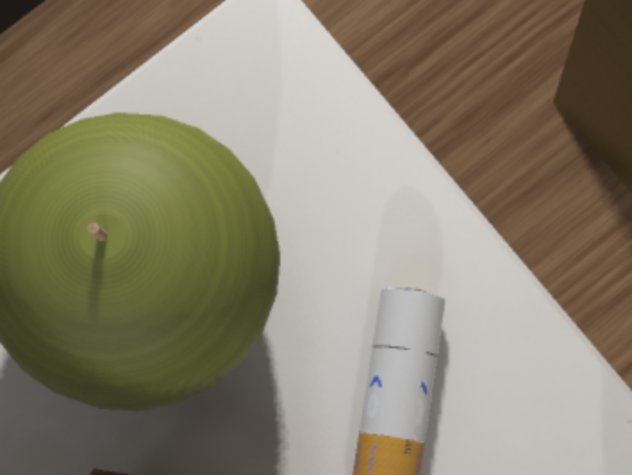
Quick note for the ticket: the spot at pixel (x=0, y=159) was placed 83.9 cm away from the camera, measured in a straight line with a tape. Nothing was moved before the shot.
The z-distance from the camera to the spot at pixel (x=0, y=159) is 83.9 cm.
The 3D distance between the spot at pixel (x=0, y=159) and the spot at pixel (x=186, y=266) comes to 57.3 cm.
